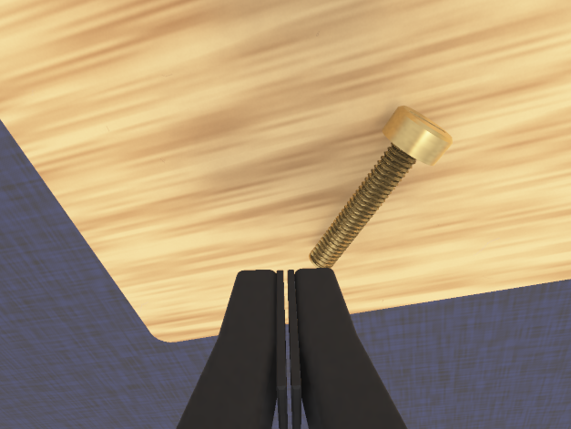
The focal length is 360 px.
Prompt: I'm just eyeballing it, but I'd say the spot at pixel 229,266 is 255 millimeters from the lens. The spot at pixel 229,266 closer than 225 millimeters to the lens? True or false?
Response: True

